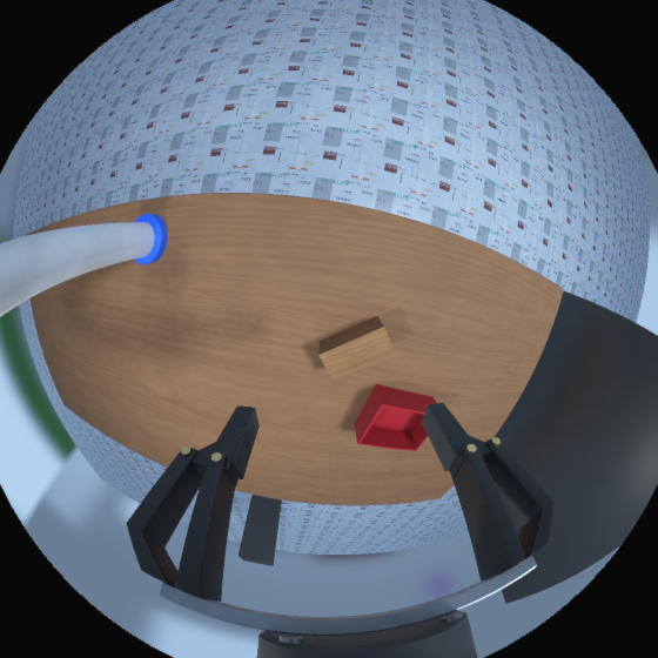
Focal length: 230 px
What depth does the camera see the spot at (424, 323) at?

About 35.4 centimetres.

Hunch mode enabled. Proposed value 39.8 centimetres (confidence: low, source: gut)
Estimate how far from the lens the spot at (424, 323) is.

About 35.4 centimetres.

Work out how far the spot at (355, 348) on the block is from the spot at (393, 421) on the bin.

About 22.1 centimetres.

